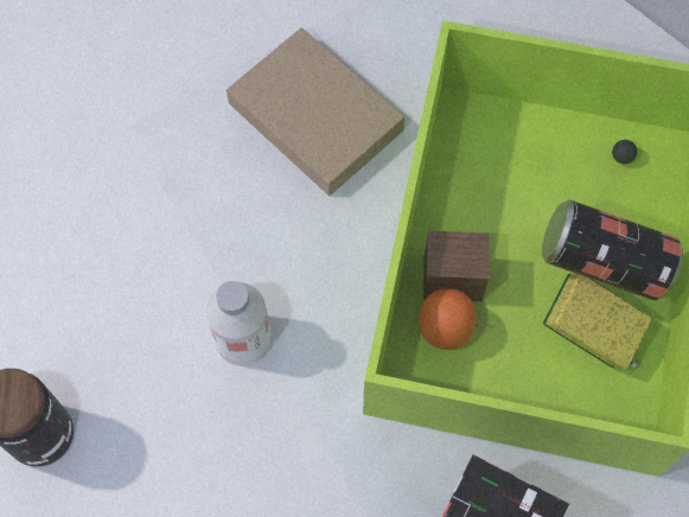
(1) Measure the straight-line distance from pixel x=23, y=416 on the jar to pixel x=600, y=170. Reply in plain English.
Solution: Close to 0.662 meters.
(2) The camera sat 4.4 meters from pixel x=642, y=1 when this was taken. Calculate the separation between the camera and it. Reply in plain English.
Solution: 4.4 meters, going by the figure you gave.
